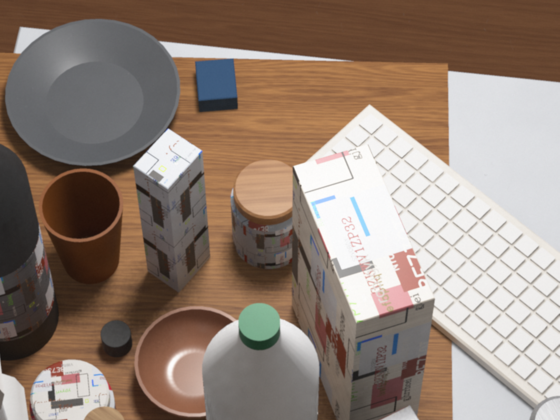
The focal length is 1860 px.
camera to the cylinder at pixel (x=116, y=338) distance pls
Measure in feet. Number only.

5.4

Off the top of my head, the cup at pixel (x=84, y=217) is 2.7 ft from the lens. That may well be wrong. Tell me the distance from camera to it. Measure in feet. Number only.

5.6

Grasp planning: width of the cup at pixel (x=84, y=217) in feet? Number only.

0.2

